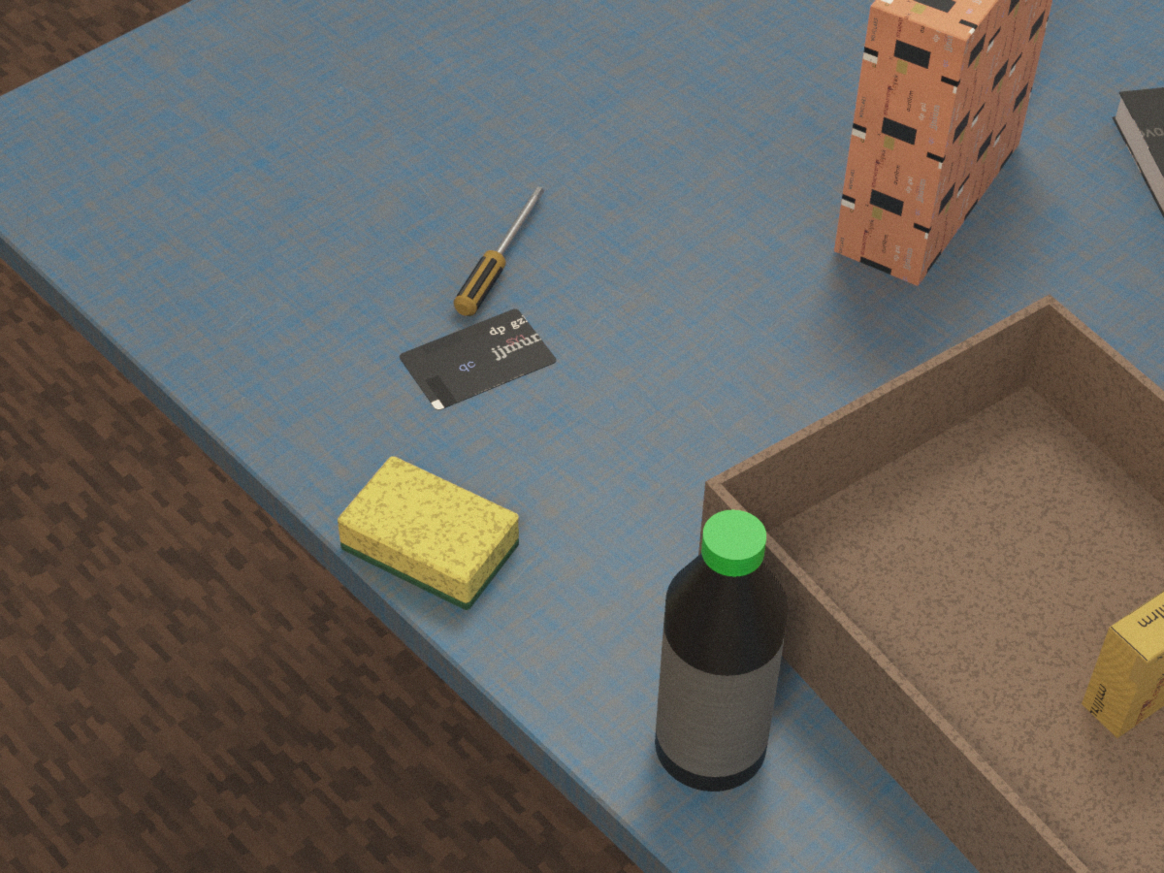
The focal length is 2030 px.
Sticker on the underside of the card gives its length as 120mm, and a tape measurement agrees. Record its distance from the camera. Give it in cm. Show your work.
Actual size ≈ 12.0 cm (given)
Edge pixels: (417, 383), (536, 334)
Size in the image = √((536 − 417)² + (383 − 334)²) = 129 px
Distance = focal length × actual size ÷ size in the image = 2030 × 12.0 ÷ 129 = 188.8 cm
